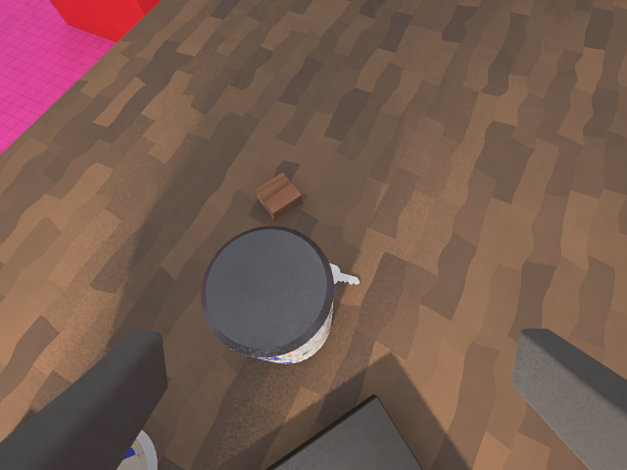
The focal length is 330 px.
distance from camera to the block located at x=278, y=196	30.6 cm
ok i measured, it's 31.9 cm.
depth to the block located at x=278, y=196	31.9 cm
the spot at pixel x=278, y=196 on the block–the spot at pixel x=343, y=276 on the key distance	10 cm
